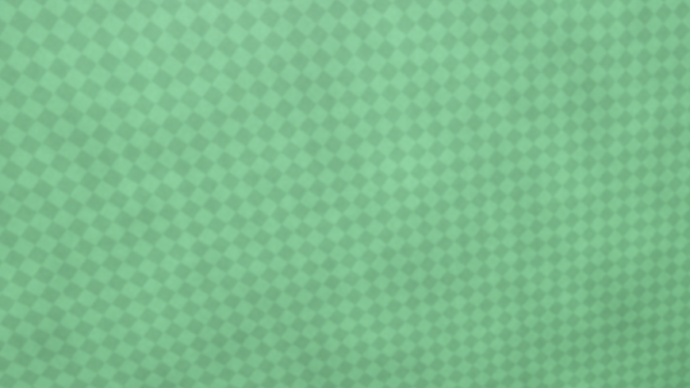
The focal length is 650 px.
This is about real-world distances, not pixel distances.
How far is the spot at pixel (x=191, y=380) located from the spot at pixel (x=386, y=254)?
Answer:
14.1cm.
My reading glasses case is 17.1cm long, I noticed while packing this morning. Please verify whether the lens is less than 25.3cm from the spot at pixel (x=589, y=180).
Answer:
No.
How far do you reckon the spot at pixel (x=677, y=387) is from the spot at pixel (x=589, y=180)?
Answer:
18.3cm.
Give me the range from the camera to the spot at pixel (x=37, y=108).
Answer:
34.4cm.
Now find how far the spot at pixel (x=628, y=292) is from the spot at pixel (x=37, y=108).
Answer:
37.6cm.
